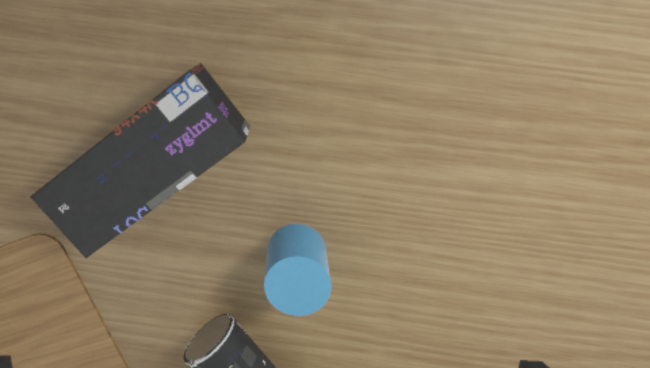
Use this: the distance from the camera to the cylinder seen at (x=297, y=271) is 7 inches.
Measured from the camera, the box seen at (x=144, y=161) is 6 inches away.
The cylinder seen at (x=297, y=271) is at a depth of 7 inches.
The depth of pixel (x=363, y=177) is 8 inches.
